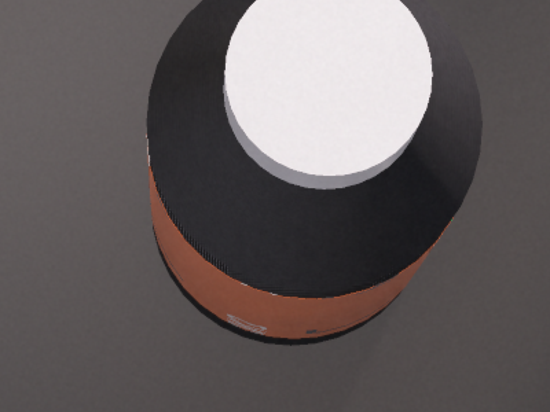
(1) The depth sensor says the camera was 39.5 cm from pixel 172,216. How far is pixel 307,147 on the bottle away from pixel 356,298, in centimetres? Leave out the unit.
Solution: 5.8
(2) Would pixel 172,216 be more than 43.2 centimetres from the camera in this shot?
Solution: no
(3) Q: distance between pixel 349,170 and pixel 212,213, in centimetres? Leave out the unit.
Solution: 3.3
